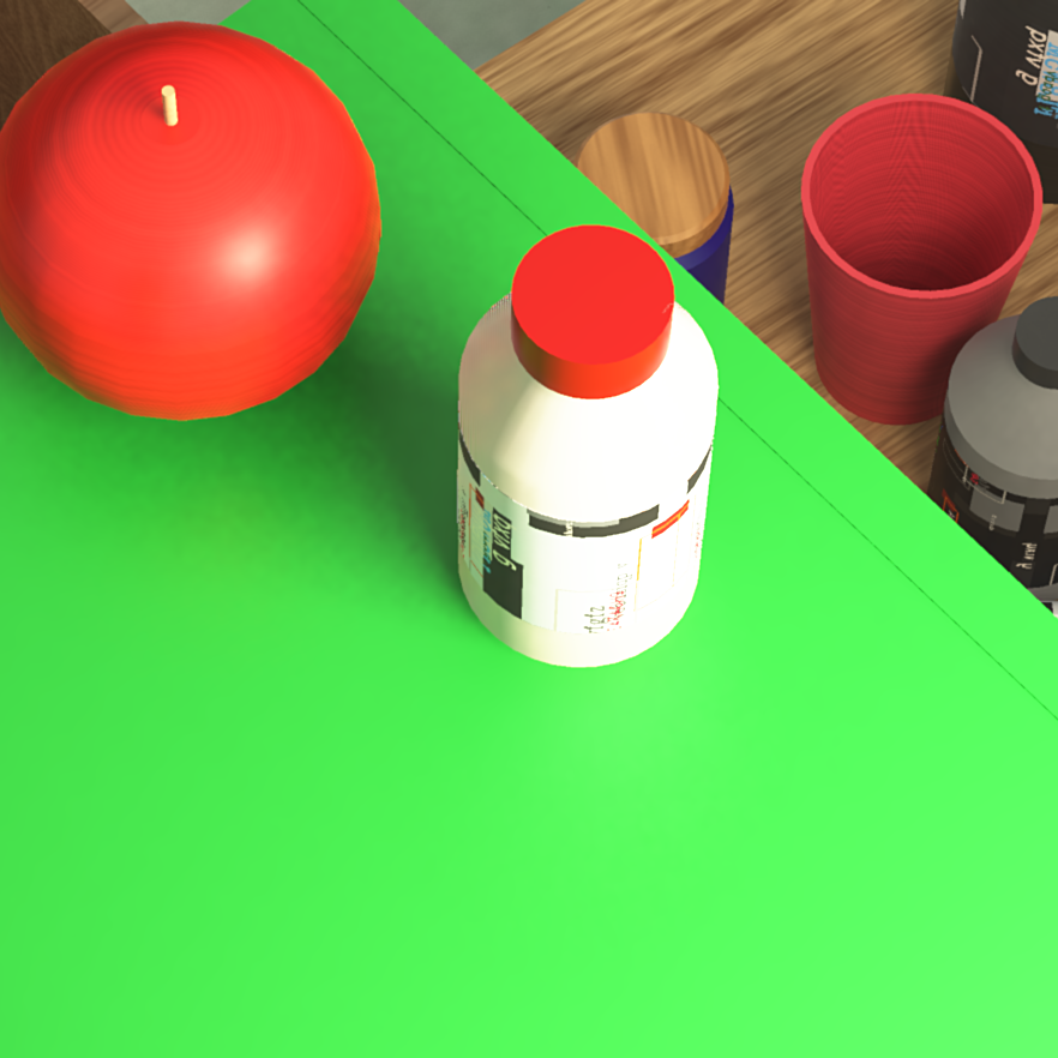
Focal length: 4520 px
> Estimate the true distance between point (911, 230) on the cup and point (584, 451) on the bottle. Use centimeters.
87.8
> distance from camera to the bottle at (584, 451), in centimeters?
84
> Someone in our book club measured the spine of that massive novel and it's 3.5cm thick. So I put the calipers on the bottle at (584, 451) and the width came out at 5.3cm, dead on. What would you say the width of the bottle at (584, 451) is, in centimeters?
5.3
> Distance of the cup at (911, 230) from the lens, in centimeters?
186.9
